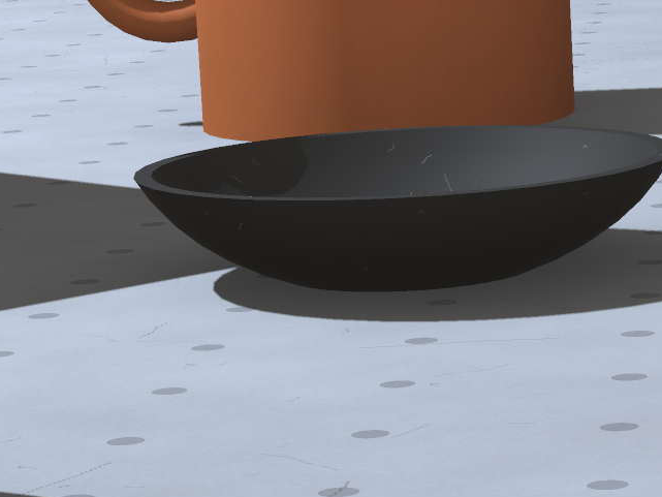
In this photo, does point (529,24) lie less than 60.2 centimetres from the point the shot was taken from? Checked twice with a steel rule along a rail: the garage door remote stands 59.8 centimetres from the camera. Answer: no
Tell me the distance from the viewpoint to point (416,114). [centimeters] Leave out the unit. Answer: 74.6
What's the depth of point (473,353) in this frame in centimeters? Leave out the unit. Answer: 48.6
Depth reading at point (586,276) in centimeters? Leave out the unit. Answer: 54.9
